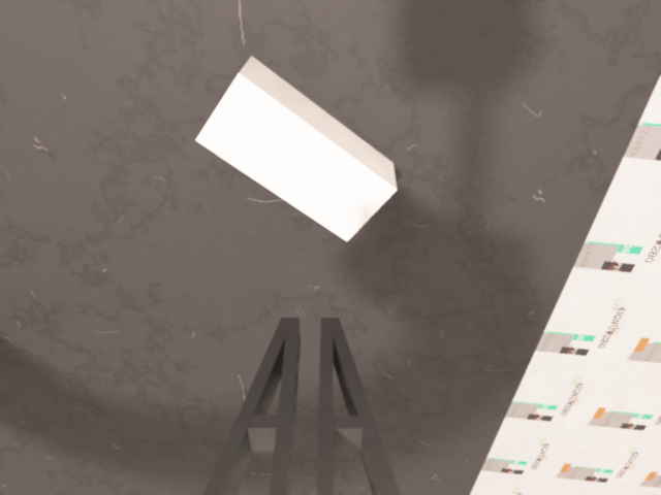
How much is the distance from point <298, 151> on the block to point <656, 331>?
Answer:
About 1515 millimetres, straight-line.
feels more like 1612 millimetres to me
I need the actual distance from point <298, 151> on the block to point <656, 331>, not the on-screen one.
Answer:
Just about 1515 millimetres.
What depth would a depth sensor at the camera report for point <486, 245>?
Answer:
Approximately 278 millimetres.
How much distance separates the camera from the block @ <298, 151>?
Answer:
About 220 millimetres from the camera.
